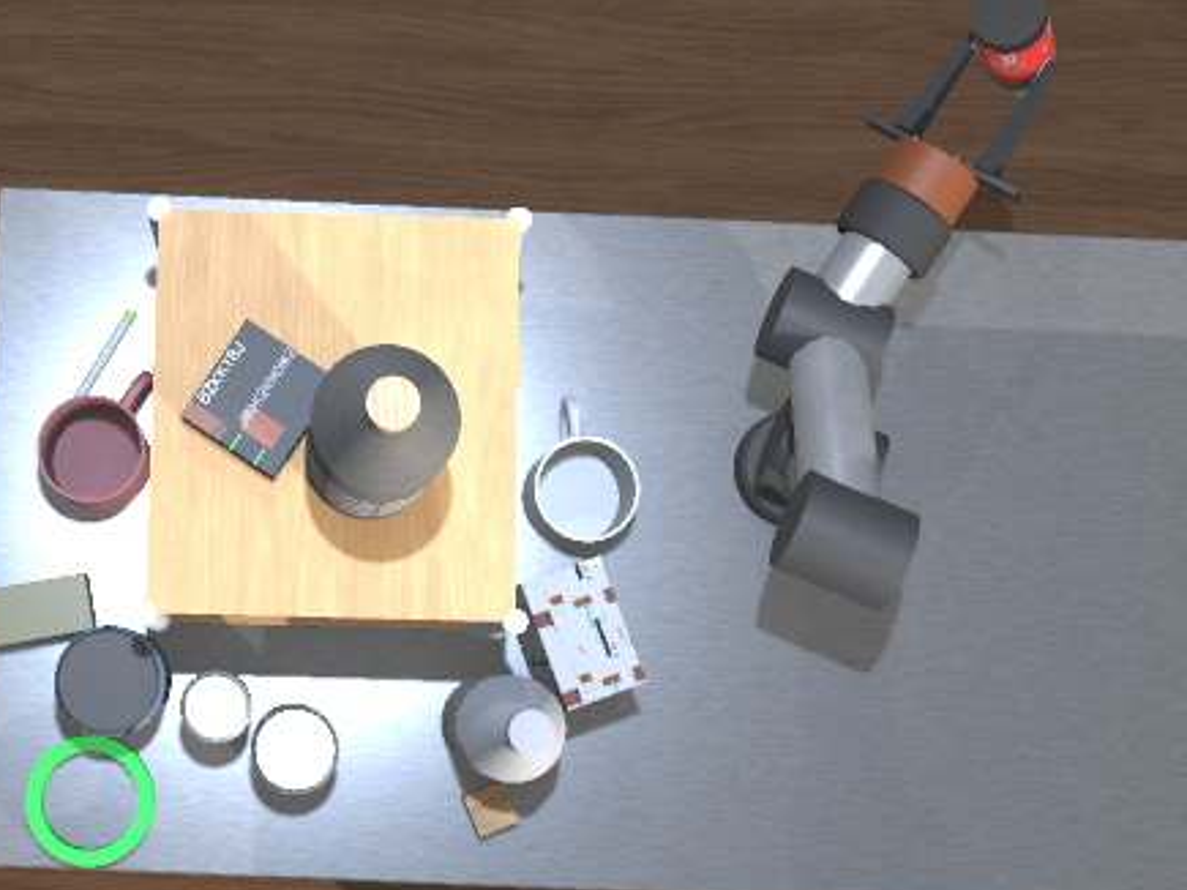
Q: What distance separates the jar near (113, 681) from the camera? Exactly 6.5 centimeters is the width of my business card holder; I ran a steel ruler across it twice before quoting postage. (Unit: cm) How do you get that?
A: True size ~ 8.4 cm
Opposite edges: (55, 681), (170, 681)
Size in the image = 170 - 55 = 115 px
Focal length ~ 2320 px
Distance from the camera = focal length * true size / size in the image = 2320 * 8.4 / 115 = 169.5 cm
